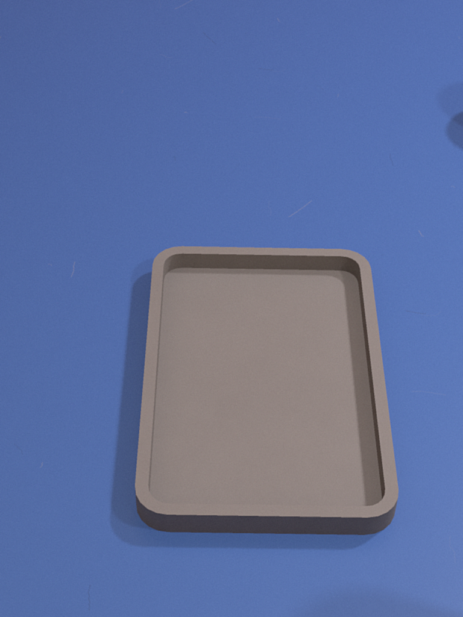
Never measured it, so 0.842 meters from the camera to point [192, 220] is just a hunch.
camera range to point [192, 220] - 0.704 meters
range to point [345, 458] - 0.569 meters
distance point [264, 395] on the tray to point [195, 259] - 0.106 meters
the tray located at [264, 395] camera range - 0.598 meters
